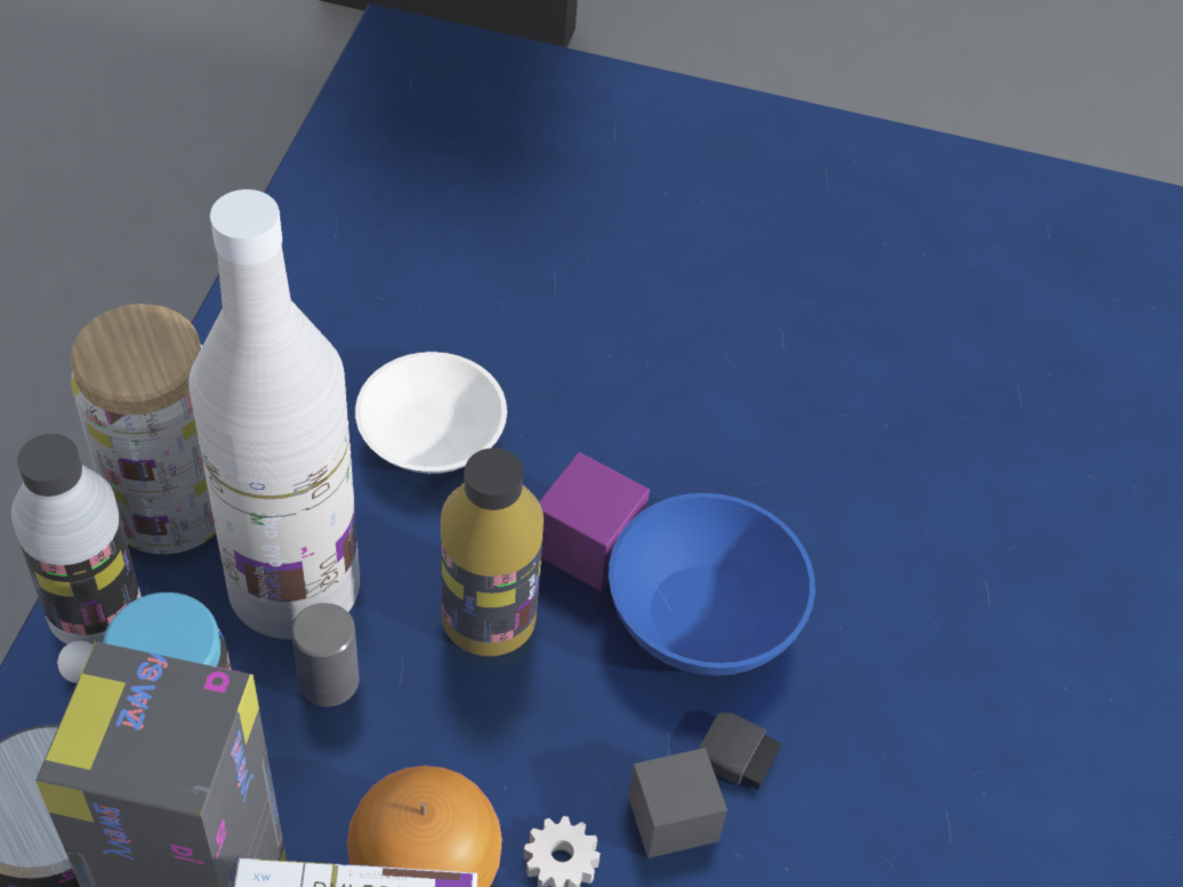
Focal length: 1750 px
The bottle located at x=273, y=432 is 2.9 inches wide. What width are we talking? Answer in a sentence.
The true width of the bottle located at x=273, y=432 is 2.9 inches.
